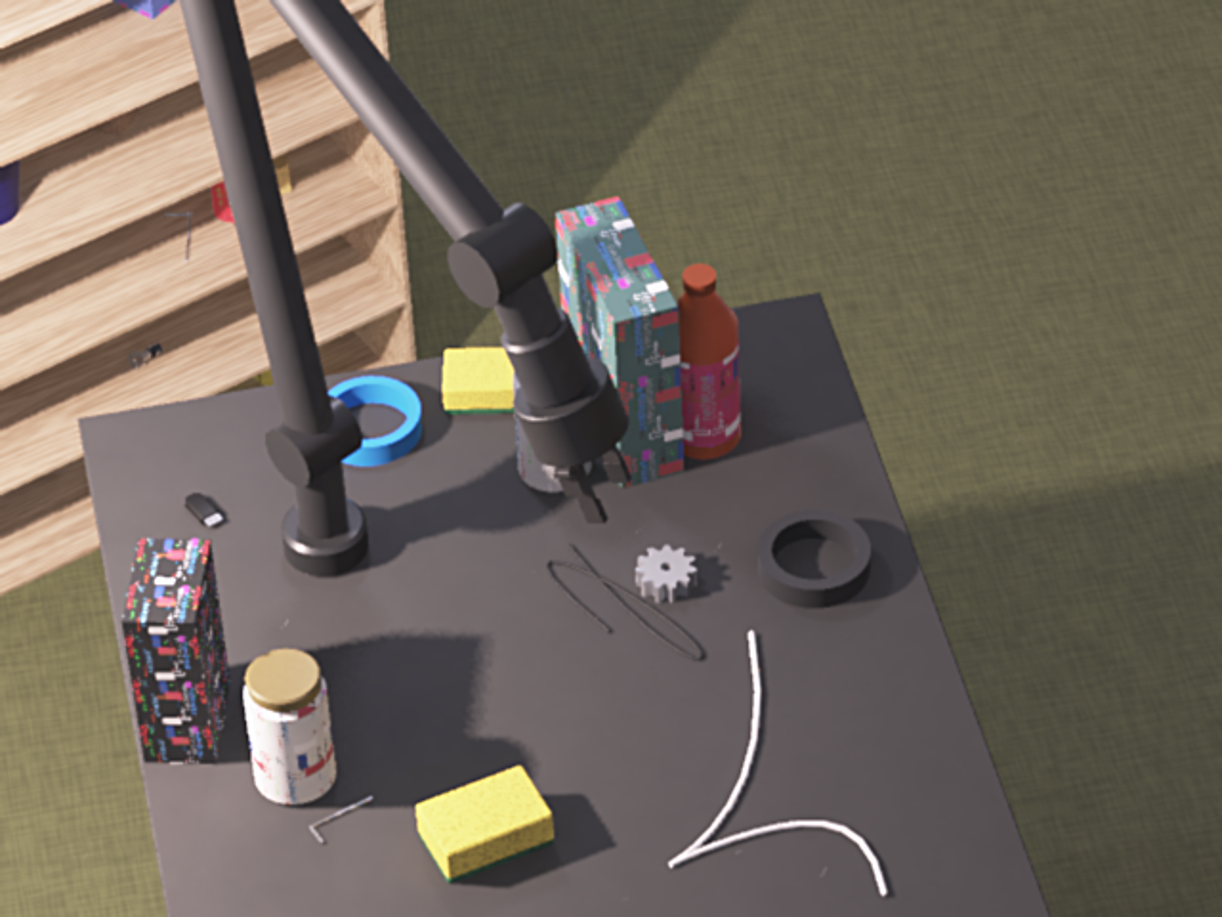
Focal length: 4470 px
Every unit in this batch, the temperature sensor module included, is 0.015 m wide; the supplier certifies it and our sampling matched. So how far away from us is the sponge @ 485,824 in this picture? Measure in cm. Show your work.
Actual size ≈ 7.0 cm
Opposite edges: (471, 786), (500, 863)
Size in pixels = √((500 - 471)² + (863 - 786)²) = 82 px
Distance = focal length · actual size / size in pixels = 4470 · 7.0 / 82 = 381.6 cm
